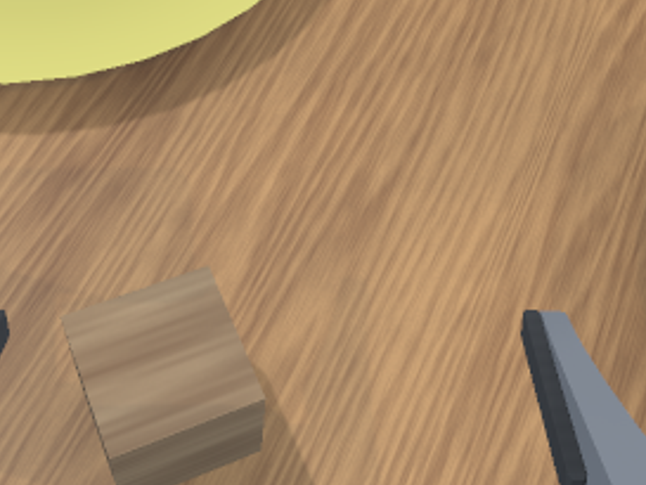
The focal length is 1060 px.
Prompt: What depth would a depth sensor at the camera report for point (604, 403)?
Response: Maybe 0.12 m.

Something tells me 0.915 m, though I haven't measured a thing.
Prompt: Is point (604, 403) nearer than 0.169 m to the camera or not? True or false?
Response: true

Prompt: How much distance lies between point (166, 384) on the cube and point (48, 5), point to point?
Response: That's roughly 0.119 m.

